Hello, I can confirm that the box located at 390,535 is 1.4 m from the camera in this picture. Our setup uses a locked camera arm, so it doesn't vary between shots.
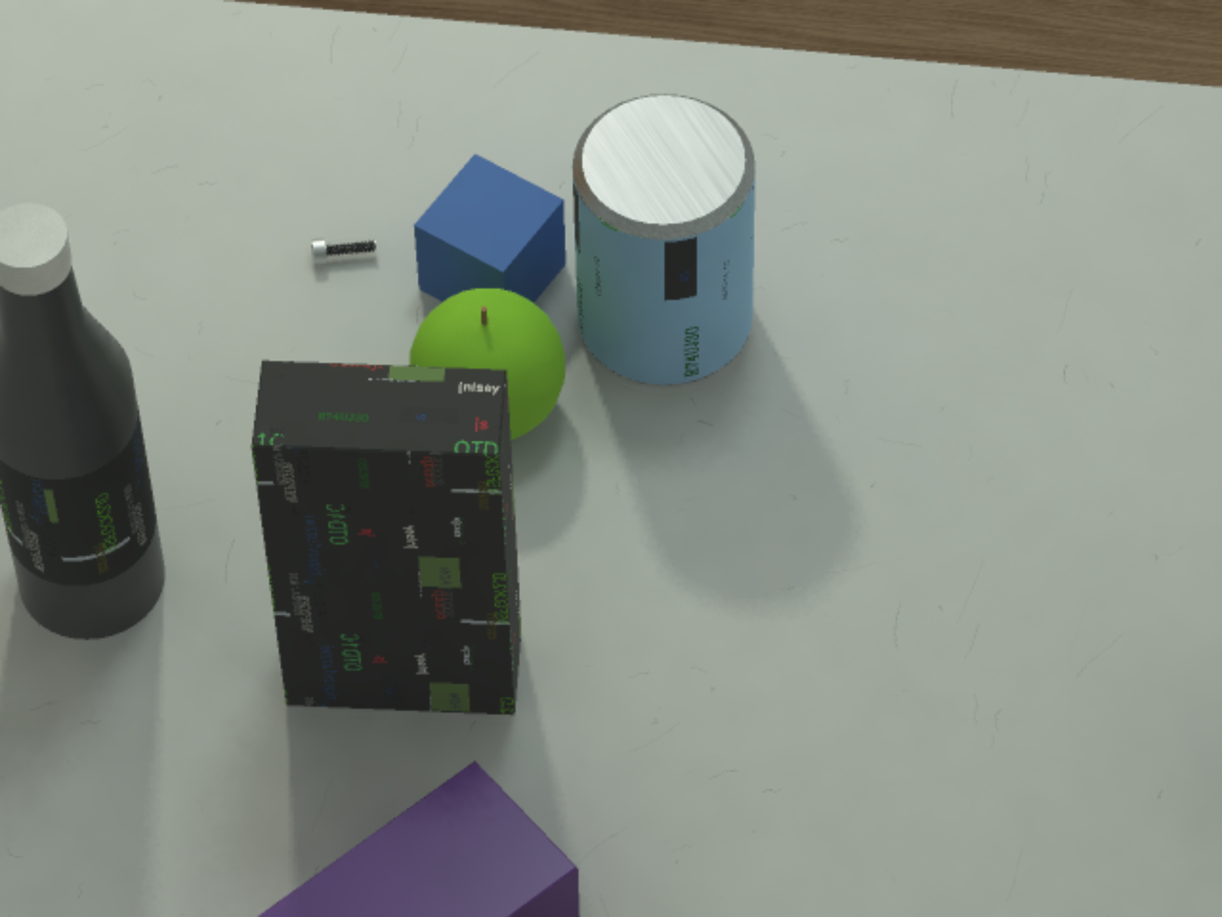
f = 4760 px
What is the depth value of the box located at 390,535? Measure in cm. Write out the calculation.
Distance = 140.0 cm (your figure)
No estimate is needed, so the answer is 140.0 cm.
